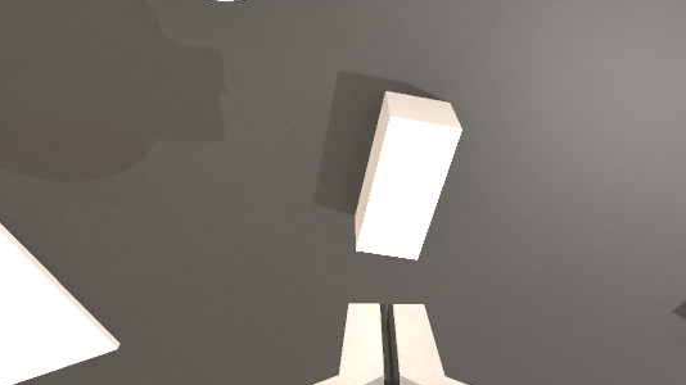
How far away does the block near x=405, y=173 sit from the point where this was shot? 180 millimetres
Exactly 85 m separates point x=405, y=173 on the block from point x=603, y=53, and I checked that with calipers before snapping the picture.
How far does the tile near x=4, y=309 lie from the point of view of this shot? 246 millimetres
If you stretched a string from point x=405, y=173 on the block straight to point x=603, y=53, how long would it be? Roughly 85 millimetres. The 85 m figure must have the wrong number or unit.
